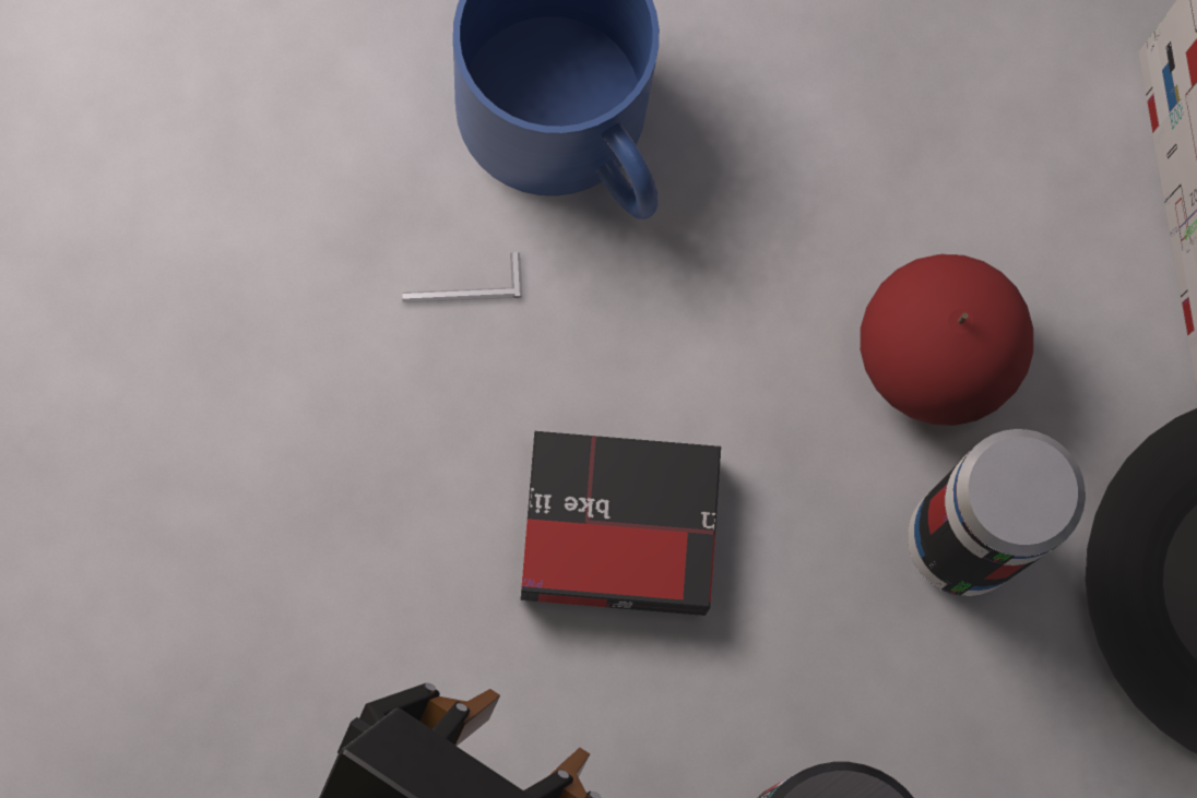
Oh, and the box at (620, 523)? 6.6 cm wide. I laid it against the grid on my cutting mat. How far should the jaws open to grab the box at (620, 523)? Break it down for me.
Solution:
True size ≈ 6.6 cm (your figure)
So the width is 6.6 cm.
